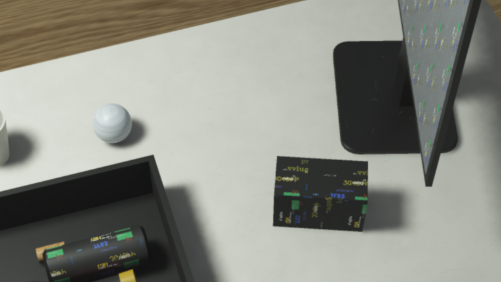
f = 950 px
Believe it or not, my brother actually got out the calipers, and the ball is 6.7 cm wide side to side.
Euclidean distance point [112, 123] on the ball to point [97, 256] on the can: 26.8 cm
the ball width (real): 6.7 cm
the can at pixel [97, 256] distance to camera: 146.1 cm
